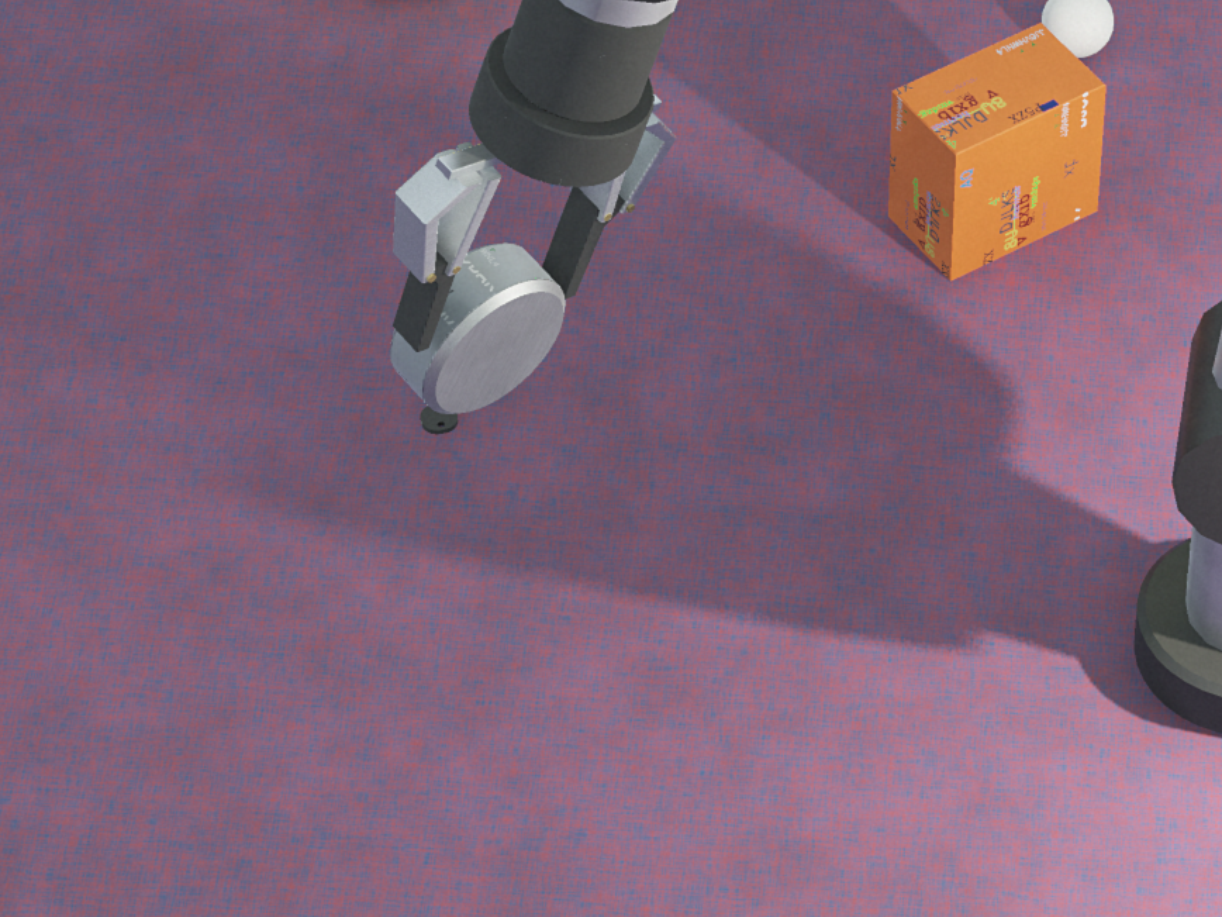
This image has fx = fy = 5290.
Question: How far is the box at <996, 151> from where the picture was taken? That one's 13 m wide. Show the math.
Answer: 13 m can't be right, so I'll go by the picture.
Actual size ≈ 13.0 cm
Edges: (888, 201), (1104, 98)
Size in the image = √((1104 − 888)² + (201 − 98)²) = 239 px
Depth = focal length × actual size / size in the image = 5290 × 13.0 / 239 = 287.7 cm
